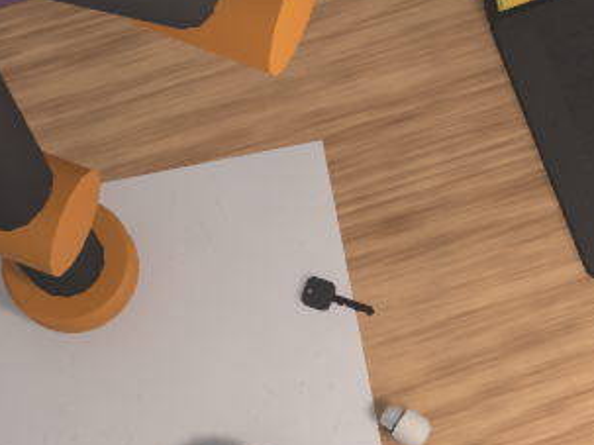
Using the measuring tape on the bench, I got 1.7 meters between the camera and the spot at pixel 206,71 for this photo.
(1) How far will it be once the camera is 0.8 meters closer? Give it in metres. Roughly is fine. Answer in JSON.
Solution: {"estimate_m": 0.9}
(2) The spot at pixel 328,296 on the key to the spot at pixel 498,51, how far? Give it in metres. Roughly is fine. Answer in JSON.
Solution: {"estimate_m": 0.3}
